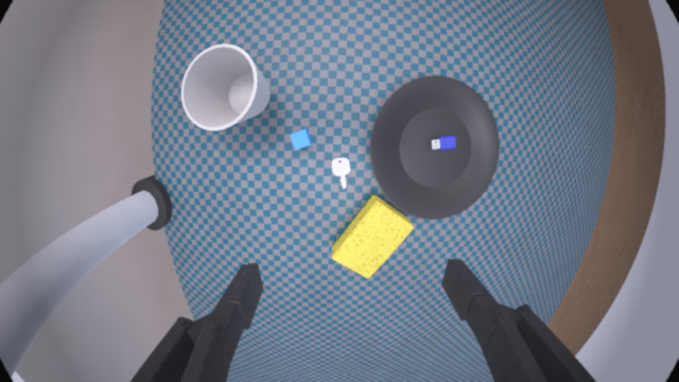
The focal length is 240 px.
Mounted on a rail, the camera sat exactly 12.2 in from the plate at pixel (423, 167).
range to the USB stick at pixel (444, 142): 11.4 in.
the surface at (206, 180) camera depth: 12.4 in.
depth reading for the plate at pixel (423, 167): 12.2 in.
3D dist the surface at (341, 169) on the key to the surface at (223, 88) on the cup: 7.5 in.
